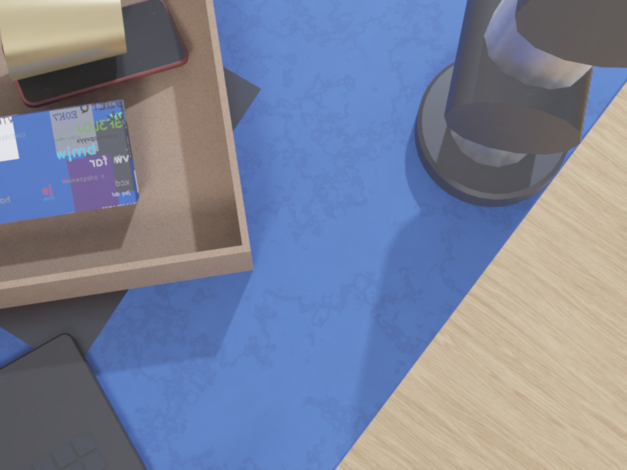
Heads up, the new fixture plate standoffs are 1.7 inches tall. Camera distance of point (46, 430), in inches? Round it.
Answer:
42
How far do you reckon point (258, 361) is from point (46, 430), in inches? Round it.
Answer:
8
